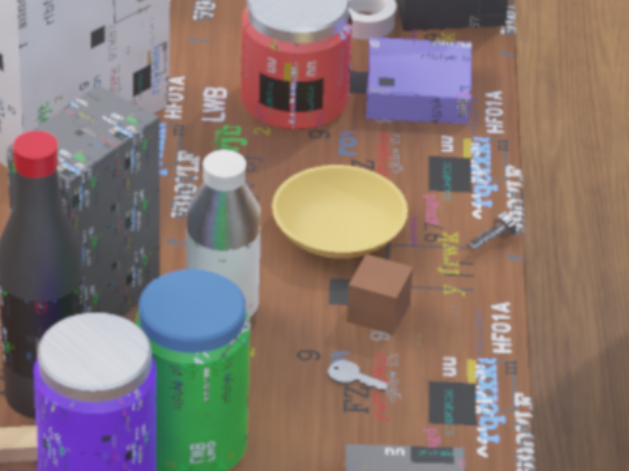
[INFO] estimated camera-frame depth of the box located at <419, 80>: 223 centimeters
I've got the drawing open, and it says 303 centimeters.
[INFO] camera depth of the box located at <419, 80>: 303 centimeters
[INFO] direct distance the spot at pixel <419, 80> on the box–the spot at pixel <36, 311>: 66 centimeters
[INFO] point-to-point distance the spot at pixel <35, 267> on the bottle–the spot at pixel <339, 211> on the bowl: 48 centimeters
